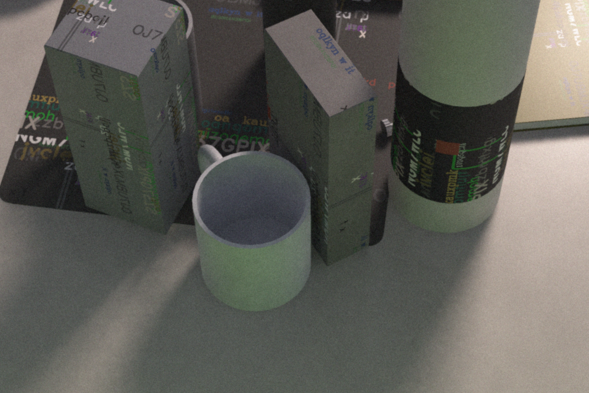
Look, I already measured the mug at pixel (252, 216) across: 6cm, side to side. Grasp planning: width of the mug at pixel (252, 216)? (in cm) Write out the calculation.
Real size ≈ 6.0 cm (as stated)
No estimate is needed, so the answer is 6.0 cm.
